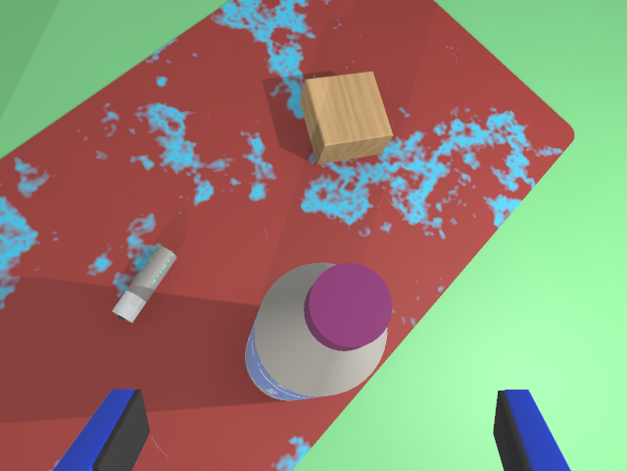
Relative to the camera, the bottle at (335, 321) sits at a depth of 19.1 cm.
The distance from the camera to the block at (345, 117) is 39.1 cm.
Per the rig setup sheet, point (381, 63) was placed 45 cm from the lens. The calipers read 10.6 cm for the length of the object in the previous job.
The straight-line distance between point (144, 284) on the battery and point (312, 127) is 16 cm.
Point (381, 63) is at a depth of 45 cm.
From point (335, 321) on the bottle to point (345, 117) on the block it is 23.1 cm.
